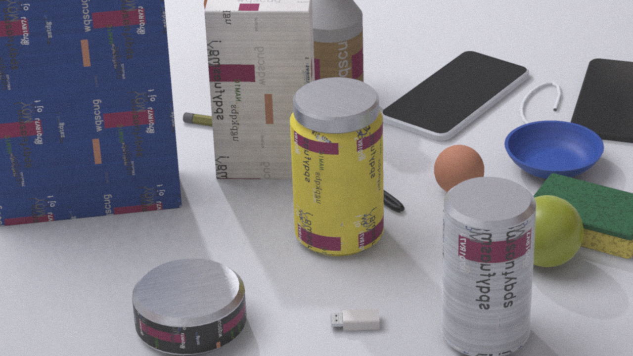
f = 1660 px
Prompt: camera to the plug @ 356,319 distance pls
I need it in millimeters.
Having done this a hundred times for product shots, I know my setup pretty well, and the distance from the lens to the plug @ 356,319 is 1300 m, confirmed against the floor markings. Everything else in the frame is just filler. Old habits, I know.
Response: About 1251 millimetres, going by the photo. Is 1300 m a typo?

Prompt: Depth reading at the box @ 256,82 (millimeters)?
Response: 1390 millimetres.

